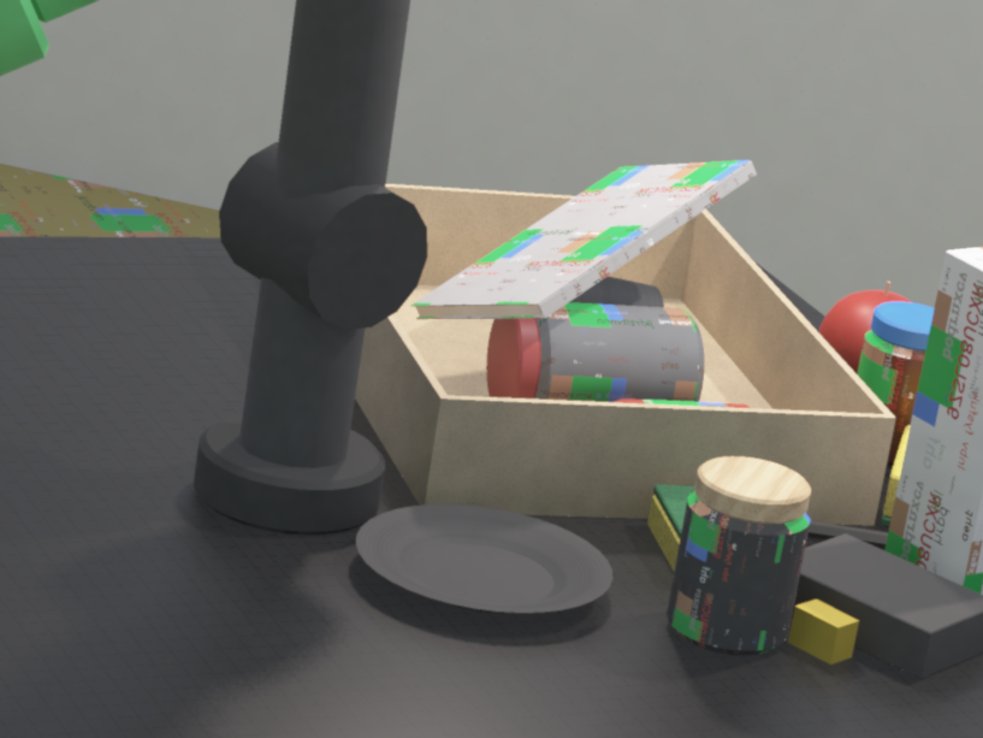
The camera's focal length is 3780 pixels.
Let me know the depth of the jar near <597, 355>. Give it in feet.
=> About 8 feet.
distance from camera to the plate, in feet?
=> About 7.4 feet.
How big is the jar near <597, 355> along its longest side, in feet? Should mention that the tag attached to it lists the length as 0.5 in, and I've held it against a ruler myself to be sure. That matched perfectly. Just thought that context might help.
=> I think there's been a mix-up: it looks like 0.5 feet, not 0.5 in.
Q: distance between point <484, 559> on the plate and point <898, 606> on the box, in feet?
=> About 0.8 feet.
